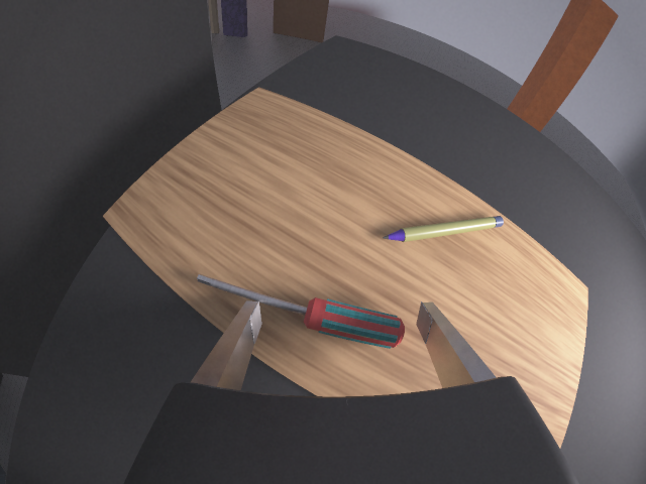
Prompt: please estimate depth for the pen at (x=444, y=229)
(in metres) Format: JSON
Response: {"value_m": 0.189}

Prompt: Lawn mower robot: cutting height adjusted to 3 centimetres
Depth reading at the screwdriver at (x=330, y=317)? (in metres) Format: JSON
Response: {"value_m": 0.14}

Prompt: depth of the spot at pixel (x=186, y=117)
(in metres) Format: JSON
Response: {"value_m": 0.573}

